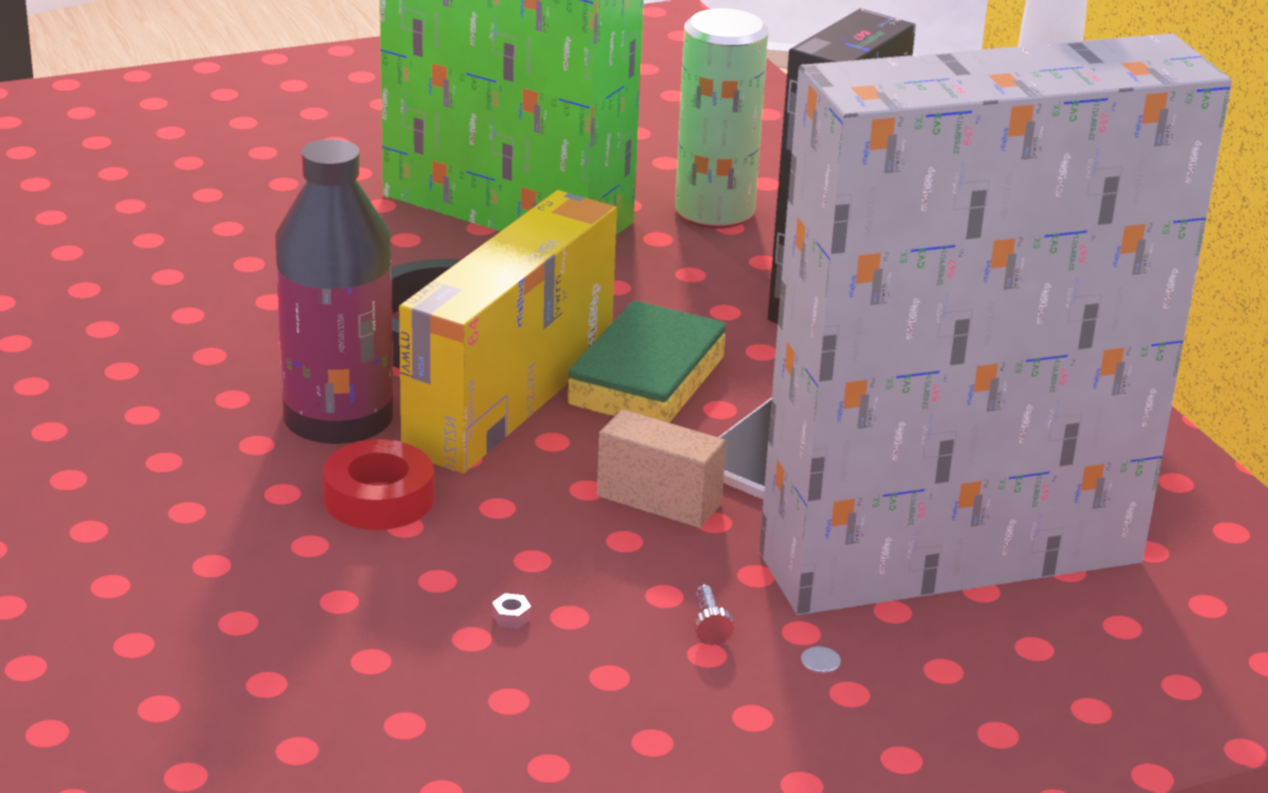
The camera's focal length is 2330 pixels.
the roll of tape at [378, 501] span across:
5.7 cm
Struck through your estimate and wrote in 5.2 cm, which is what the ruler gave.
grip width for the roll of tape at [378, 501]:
5.2 cm
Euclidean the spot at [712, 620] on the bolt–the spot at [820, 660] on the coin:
5.1 cm
